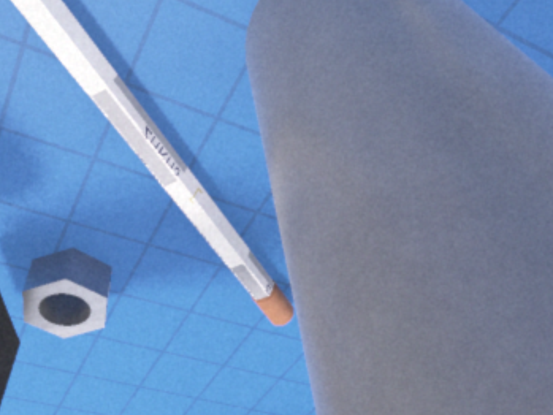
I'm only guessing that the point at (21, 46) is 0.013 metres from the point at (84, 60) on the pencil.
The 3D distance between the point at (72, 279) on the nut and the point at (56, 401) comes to 0.071 metres.
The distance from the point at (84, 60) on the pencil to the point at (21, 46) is 0.014 metres.
